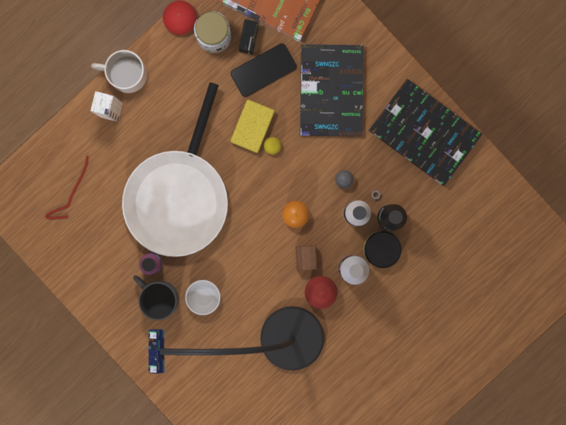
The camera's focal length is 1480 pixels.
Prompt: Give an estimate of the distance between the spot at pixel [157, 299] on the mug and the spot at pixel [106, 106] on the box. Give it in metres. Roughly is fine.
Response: 0.5 metres

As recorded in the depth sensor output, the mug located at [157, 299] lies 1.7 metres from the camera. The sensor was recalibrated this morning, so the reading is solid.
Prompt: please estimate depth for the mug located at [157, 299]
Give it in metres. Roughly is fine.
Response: 1.7 metres

